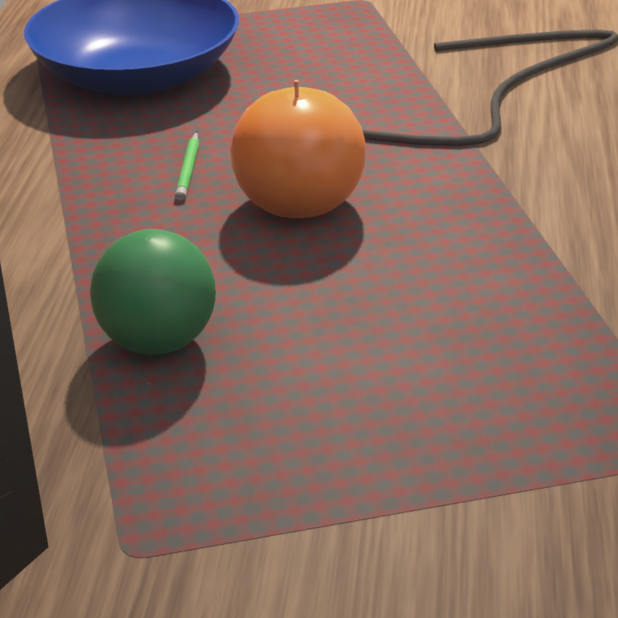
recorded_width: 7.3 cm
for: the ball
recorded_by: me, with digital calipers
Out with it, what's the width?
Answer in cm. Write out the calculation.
Actual span ~ 7.3 cm (as stated)
So the width is 7.3 cm.
